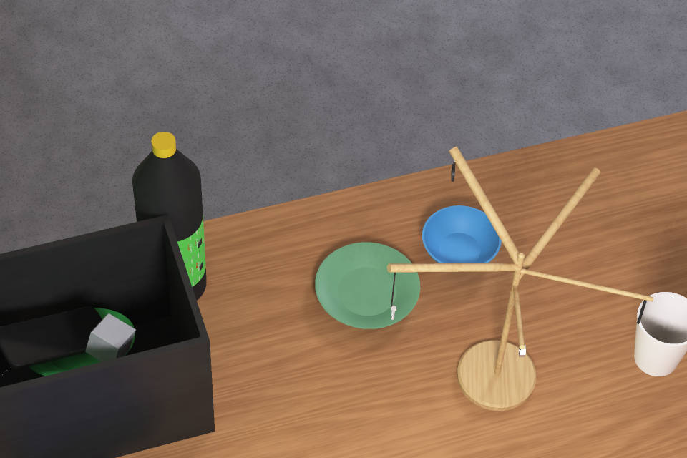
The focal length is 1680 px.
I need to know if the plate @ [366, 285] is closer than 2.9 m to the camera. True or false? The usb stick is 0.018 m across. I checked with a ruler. true
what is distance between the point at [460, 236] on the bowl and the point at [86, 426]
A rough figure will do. It comes to 0.6 m.
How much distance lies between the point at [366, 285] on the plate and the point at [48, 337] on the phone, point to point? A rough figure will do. I get 0.5 m.
